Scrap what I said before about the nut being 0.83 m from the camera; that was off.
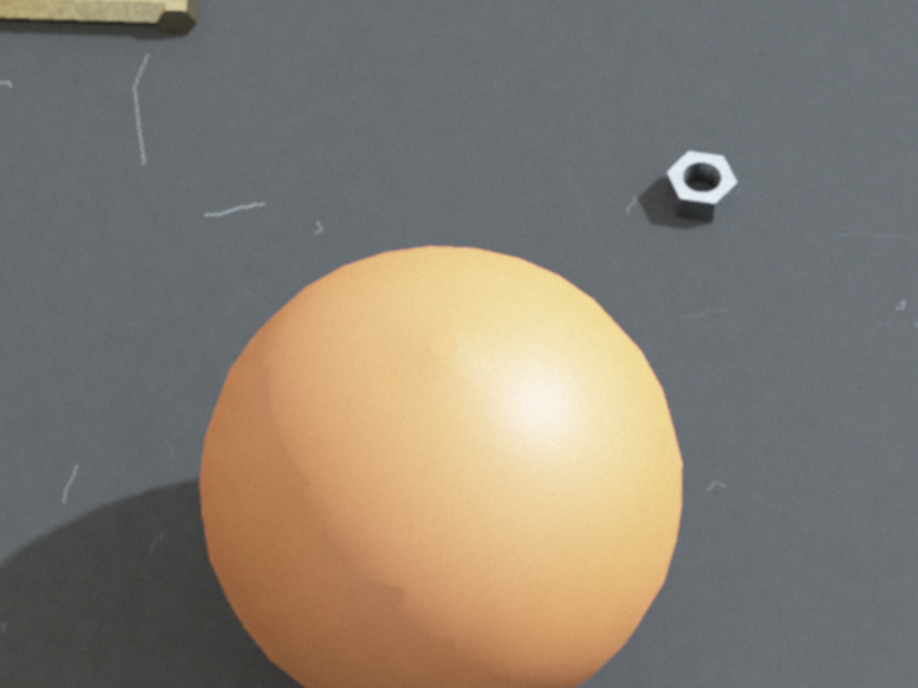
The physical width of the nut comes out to 0.011 m.
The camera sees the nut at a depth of 0.524 m.
